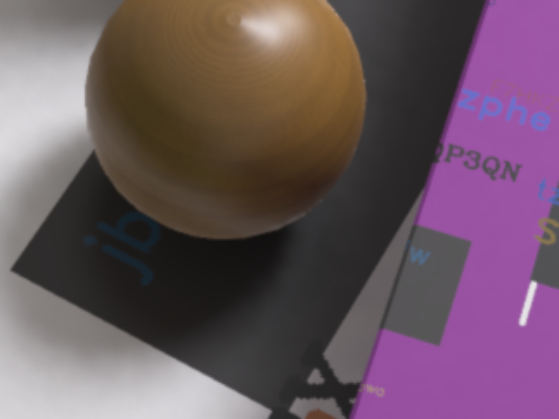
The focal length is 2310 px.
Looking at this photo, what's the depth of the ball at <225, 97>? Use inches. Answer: Approx. 17.3 inches.
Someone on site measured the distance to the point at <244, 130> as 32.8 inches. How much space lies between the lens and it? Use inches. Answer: 32.8 inches.
